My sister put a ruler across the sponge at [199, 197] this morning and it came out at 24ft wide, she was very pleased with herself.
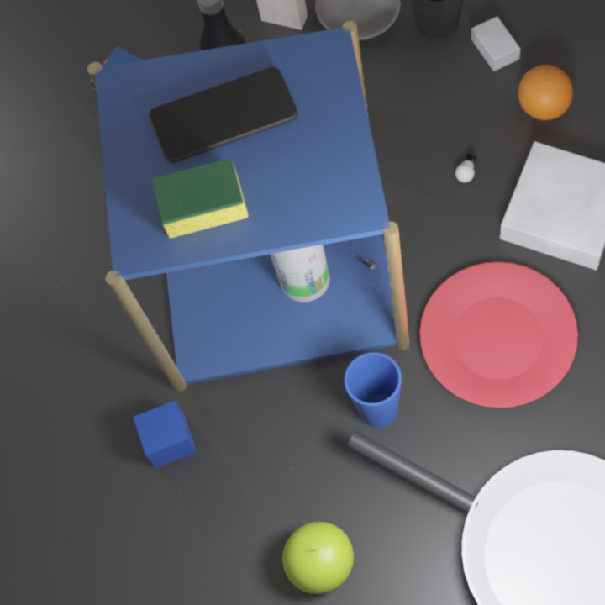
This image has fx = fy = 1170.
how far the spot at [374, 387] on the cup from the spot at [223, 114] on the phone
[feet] roughly 1.3ft
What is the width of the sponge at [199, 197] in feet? That 24ft doesn't fit this picture. I'd estimate 0.3ft.
